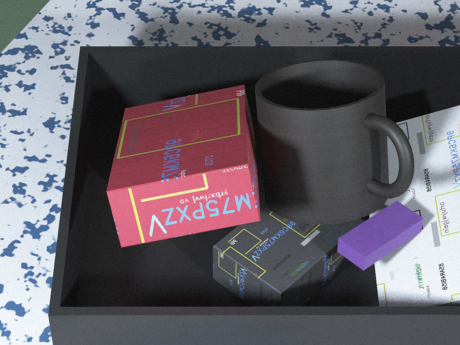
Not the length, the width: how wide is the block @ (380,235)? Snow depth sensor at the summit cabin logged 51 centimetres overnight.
2.8 centimetres
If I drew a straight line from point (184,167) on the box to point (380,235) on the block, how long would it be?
14.7 centimetres
